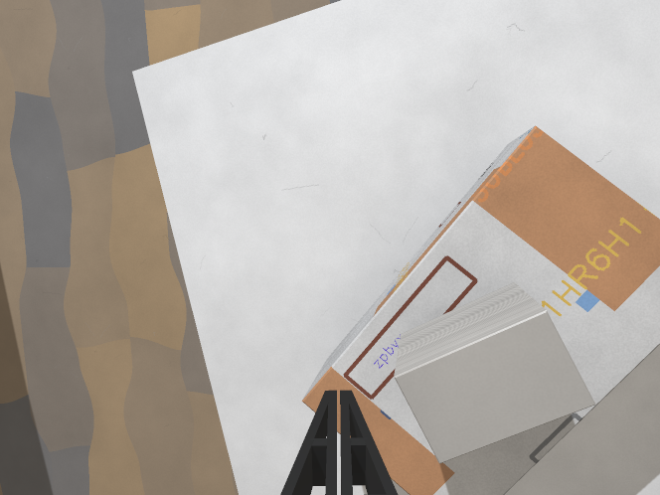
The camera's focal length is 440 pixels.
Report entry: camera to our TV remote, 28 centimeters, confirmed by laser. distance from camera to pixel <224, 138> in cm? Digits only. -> 25.7
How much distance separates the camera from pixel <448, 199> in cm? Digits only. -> 23.5
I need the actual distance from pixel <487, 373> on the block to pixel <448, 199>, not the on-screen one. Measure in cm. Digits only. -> 11.9
